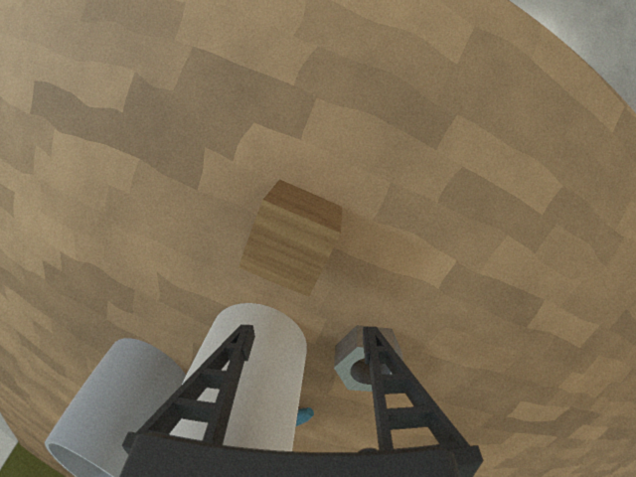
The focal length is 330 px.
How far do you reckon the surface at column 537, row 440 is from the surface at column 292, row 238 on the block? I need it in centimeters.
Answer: I get 34.3 cm.
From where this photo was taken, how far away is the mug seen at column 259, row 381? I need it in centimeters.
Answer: 14.6 cm or so.
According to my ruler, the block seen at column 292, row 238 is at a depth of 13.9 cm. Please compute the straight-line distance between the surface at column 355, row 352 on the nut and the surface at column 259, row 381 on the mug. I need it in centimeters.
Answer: I get 6 cm.
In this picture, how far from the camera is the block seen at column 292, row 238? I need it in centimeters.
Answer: 13.9 cm from the camera.
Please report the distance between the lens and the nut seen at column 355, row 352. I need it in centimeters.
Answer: The depth is 18.1 cm.
